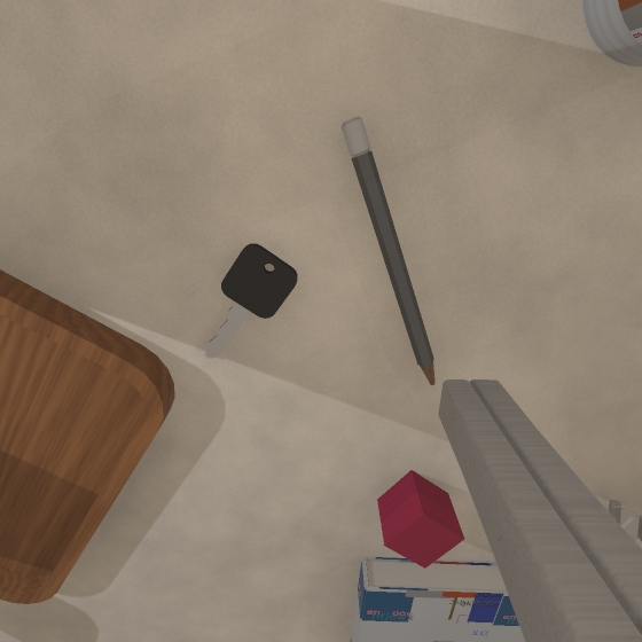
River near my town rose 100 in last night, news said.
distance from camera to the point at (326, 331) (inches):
6.4
